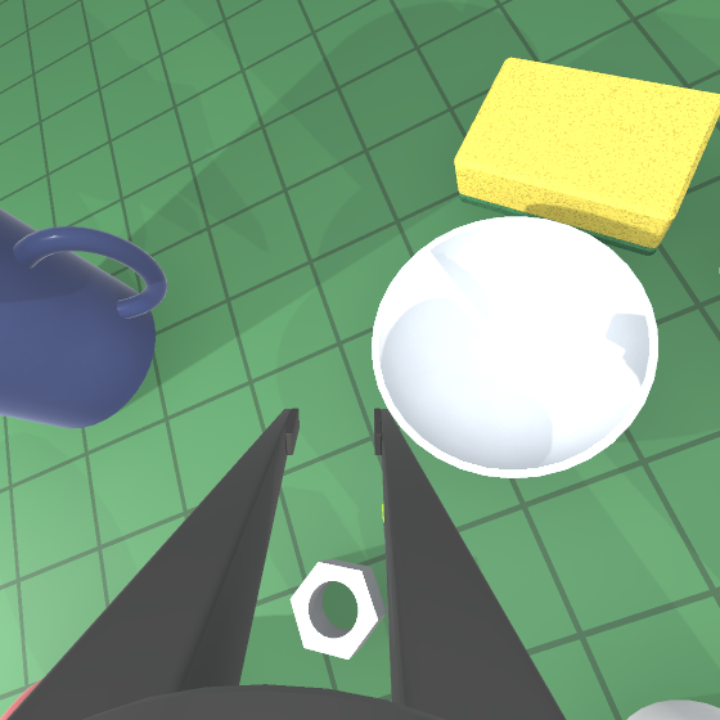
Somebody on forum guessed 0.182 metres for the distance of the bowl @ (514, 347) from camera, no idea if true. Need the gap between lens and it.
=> 0.225 metres.
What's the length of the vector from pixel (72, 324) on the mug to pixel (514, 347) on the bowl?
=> 0.196 metres.
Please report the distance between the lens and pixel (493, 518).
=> 0.212 metres.
